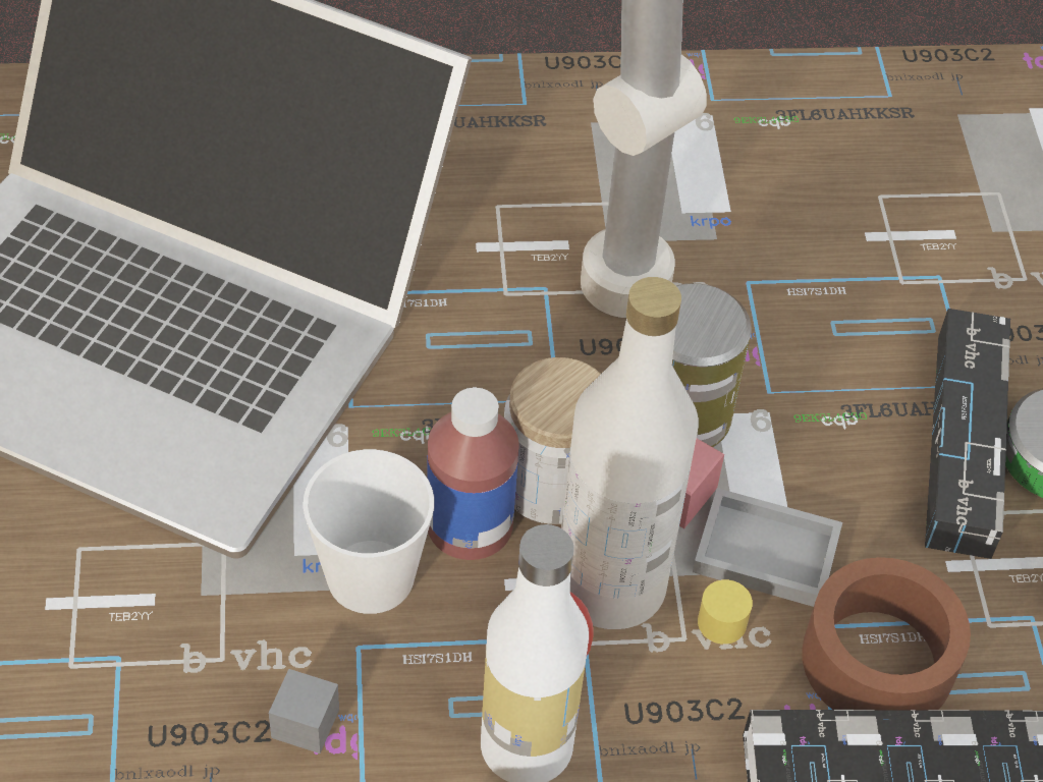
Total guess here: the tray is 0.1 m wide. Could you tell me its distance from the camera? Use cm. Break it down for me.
Physical span ≈ 9.0 cm
Endpoints: (704, 529), (832, 565)
Apparent span = √((832 - 704)² + (565 - 529)²) = 133 px
Focal length ≈ 1980 px
Depth = focal length · physical span / apparent span = 1980 · 9.0 / 133 = 134.0 cm
